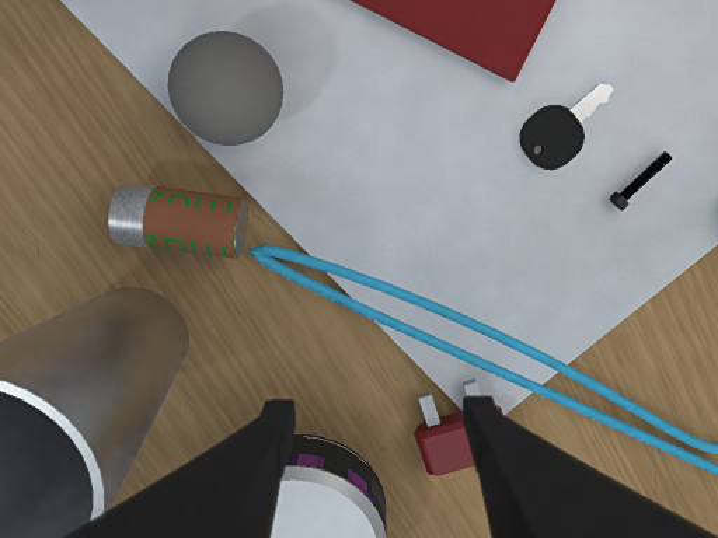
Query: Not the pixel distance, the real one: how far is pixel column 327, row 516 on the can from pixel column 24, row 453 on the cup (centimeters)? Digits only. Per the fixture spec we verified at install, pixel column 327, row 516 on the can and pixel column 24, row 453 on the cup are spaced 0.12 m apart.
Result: 12
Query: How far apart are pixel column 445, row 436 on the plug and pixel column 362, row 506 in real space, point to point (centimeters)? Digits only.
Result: 4.7
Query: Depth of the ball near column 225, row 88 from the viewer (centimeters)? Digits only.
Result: 19.9
